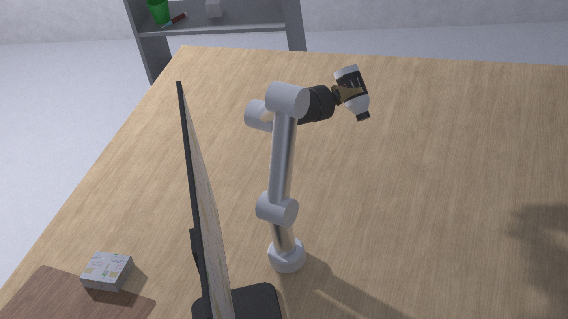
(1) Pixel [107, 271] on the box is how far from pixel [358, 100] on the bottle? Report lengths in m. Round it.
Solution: Approx. 0.6 m.
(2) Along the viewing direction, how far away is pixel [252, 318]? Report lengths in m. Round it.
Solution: Approx. 1.3 m.
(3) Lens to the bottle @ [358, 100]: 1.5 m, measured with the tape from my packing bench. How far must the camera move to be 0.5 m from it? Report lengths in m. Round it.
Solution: 1 m.
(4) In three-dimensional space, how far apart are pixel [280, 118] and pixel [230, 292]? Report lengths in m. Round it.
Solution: Approx. 0.3 m.
